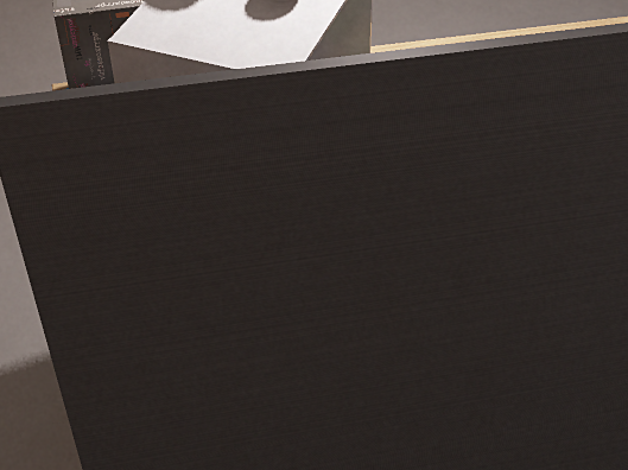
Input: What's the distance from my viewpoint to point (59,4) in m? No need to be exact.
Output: 1.9
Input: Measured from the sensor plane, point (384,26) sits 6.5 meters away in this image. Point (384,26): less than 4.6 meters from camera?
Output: No.
